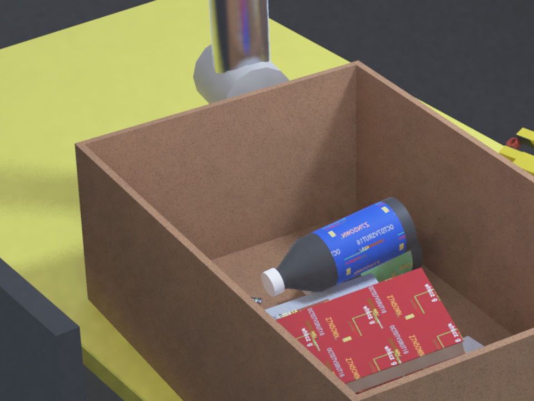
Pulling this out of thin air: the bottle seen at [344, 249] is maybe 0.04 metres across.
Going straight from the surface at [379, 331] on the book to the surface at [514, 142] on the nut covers 0.48 metres.
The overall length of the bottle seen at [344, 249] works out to 0.19 metres.
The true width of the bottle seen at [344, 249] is 0.07 metres.
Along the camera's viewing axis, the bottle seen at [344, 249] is 2.05 metres out.
